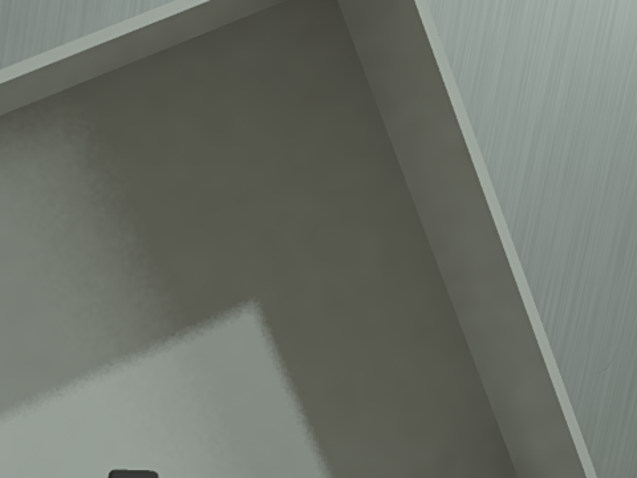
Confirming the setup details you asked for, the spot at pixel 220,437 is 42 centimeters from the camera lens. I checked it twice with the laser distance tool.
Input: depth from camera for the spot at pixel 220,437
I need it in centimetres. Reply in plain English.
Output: 42 centimeters, as you mentioned.
